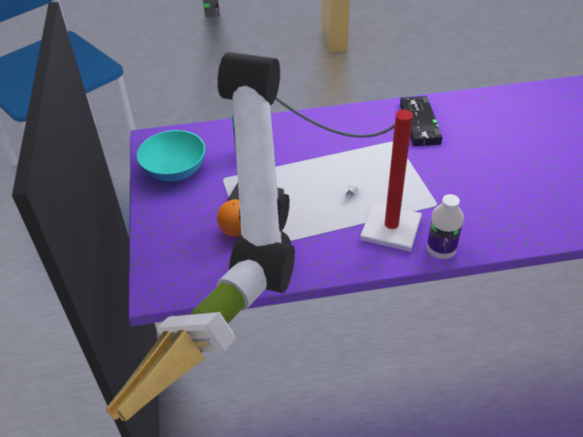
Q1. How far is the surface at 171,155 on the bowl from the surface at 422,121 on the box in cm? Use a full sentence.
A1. Measured in 3D, the distance from the surface at 171,155 on the bowl to the surface at 422,121 on the box is 59 centimeters.

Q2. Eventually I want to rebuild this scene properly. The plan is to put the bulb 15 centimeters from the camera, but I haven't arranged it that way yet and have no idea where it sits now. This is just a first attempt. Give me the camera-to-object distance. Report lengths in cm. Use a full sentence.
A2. The distance from the camera to the bulb is 140 centimeters.

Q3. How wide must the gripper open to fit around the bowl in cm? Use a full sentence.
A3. The width across the bowl works out to 15 centimeters.

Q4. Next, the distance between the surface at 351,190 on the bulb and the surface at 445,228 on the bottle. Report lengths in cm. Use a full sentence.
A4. A straight line from the surface at 351,190 on the bulb to the surface at 445,228 on the bottle would be 25 centimeters long.

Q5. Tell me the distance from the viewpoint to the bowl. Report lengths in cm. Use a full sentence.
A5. The depth of the bowl is 151 centimeters.

